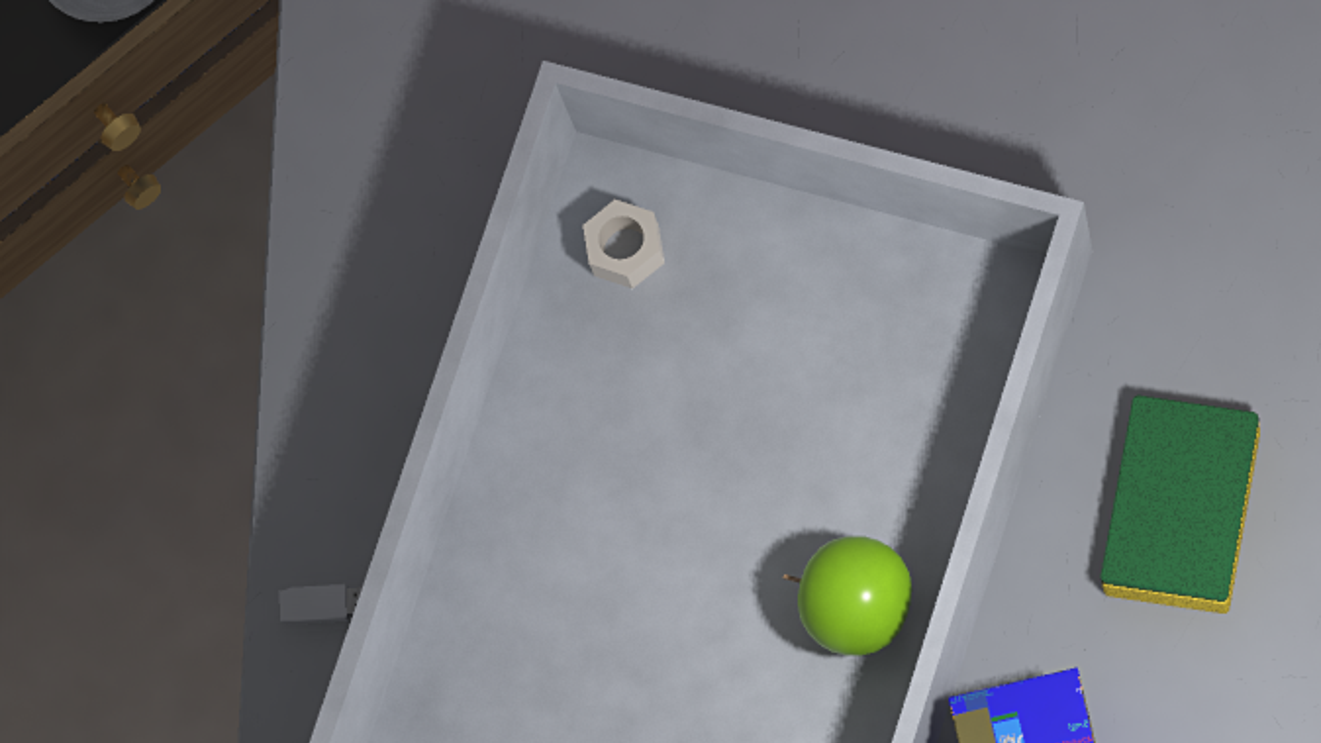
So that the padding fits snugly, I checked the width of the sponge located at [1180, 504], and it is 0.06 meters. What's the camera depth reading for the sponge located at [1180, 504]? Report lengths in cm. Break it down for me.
Actual size = 6.0 cm (given)
Opposite edges: (1115, 492), (1244, 515)
Apparent size = √((1244 - 1115)² + (515 - 492)²) = 131 px
Focal length ≈ 5380 px
Depth = focal length · actual size / apparent size = 5380 · 6.0 / 131 = 246.4 cm
